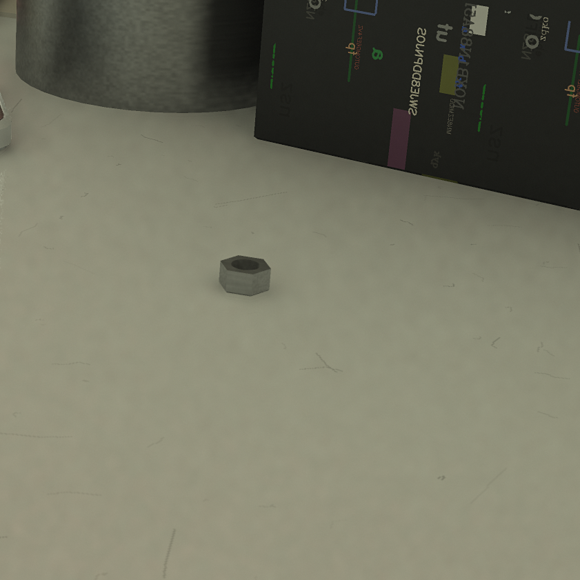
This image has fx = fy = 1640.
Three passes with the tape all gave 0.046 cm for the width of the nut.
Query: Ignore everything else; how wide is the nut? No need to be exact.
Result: It looks closer to 1 cm, so I'd double-check that 0.046 cm.
